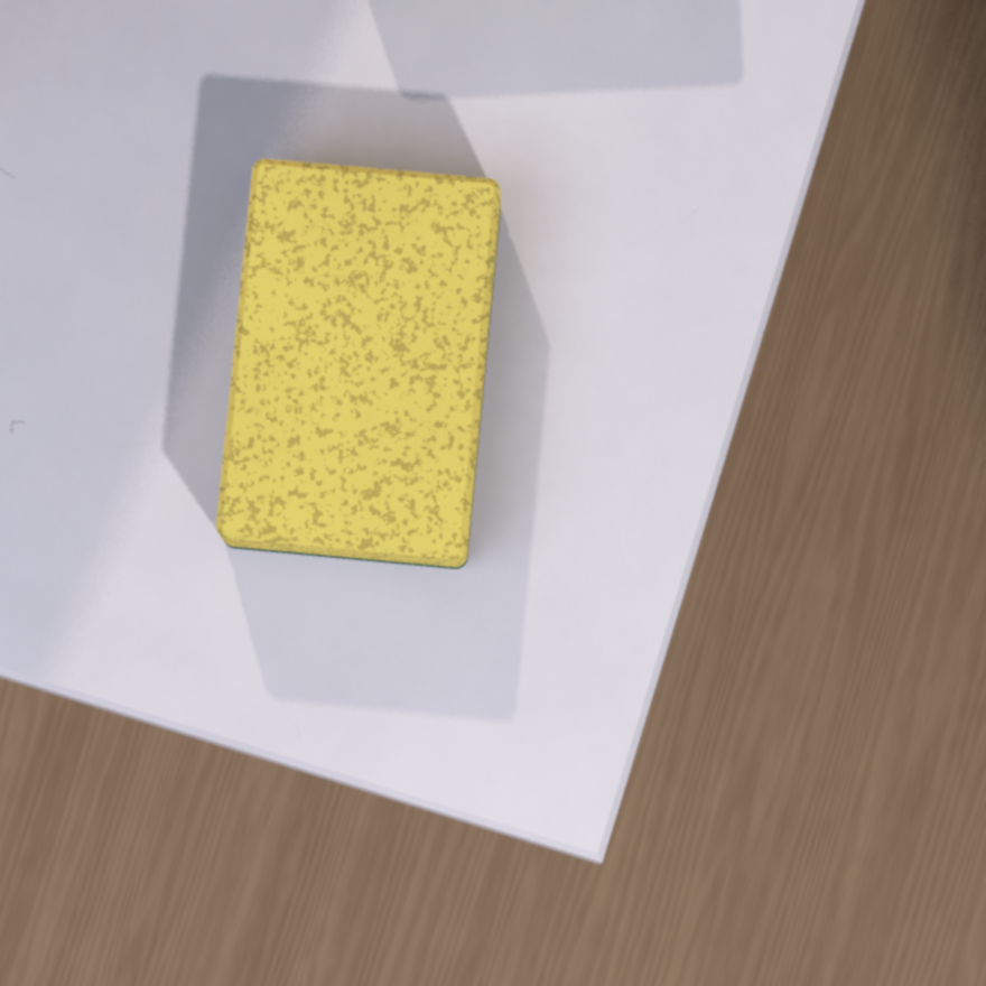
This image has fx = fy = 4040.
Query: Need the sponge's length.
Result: about 111 millimeters
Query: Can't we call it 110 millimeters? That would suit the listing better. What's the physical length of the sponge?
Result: about 111 millimeters
